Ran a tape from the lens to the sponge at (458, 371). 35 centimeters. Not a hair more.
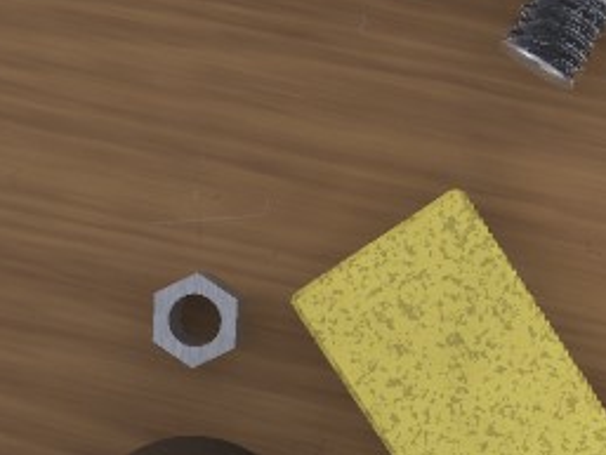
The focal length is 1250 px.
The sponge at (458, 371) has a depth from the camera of 35 centimeters.
